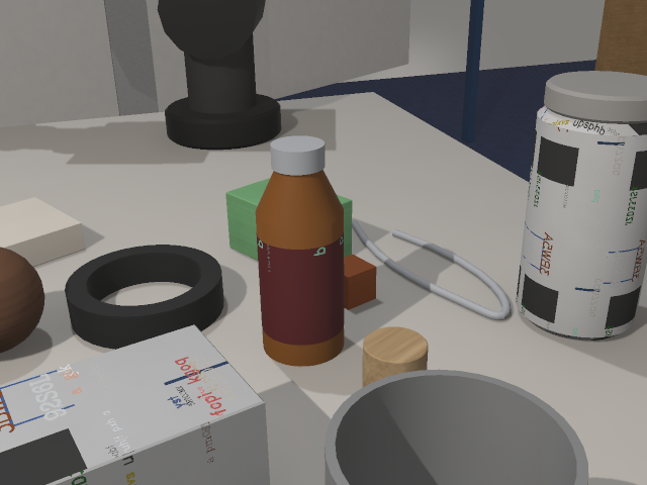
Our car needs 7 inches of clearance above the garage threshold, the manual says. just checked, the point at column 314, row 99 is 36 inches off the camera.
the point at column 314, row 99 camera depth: 36 inches
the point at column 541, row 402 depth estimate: 8 inches
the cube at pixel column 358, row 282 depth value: 17 inches
